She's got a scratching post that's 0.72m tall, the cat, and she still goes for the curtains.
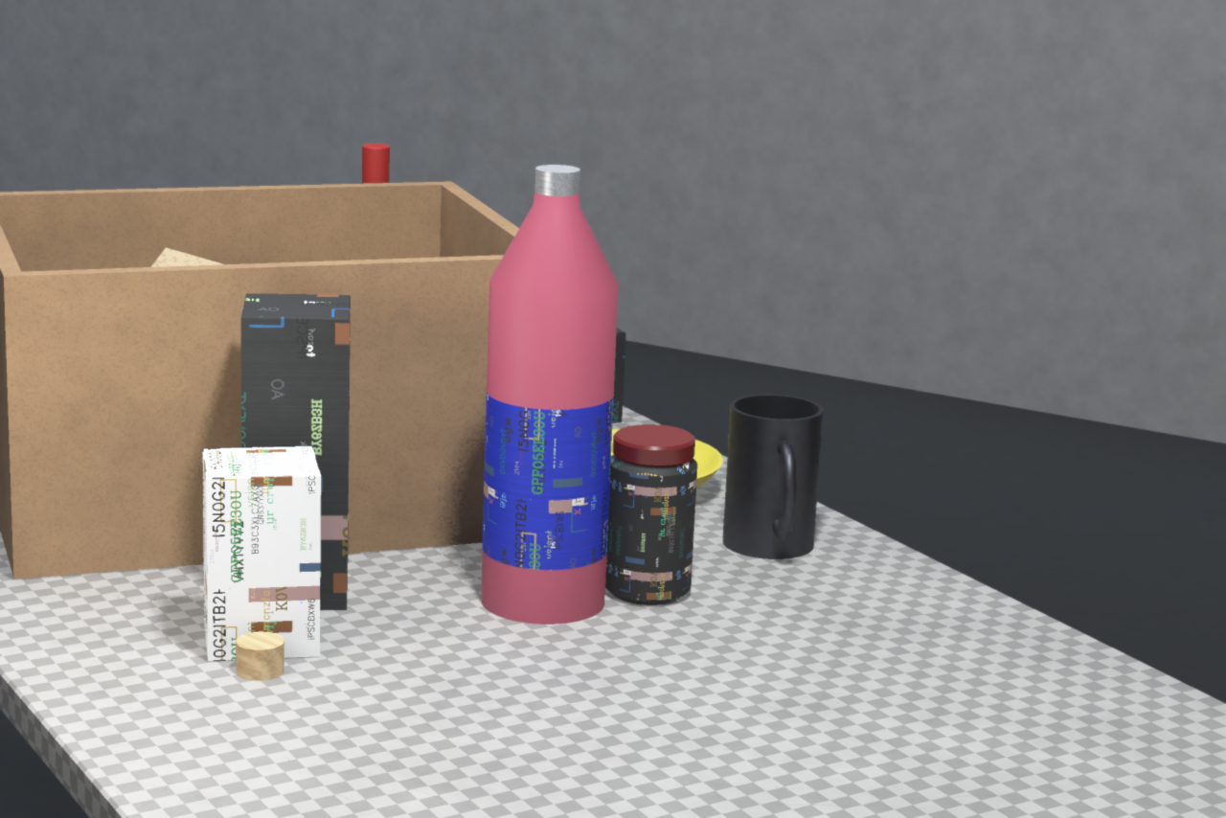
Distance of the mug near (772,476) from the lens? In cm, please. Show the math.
Physical span ≈ 6.9 cm
Edge pixels: (726, 474), (818, 479)
Apparent span = √((818 − 726)² + (479 − 474)²) = 92 px
Focal length ≈ 2300 px
Depth = focal length × physical span ÷ apparent span = 2300 × 6.9 ÷ 92 = 172.5 cm
